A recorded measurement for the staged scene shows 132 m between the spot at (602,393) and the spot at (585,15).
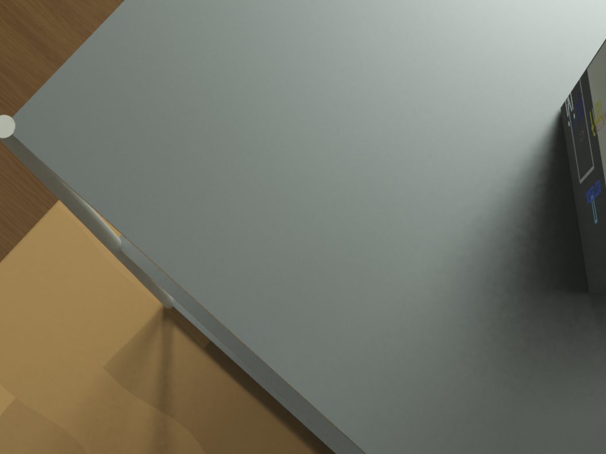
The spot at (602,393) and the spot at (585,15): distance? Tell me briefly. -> That 132 m doesn't fit this picture. I'd estimate 132 mm.
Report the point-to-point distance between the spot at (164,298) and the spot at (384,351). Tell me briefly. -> ~472 mm
